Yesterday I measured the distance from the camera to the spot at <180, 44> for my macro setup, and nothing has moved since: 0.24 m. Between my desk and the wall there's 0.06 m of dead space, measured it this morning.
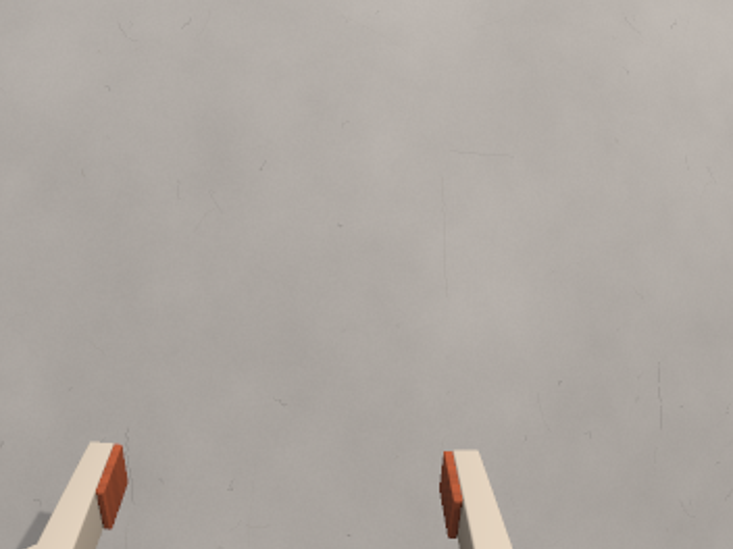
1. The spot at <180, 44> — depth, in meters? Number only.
0.24
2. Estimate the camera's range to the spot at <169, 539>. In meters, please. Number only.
0.226
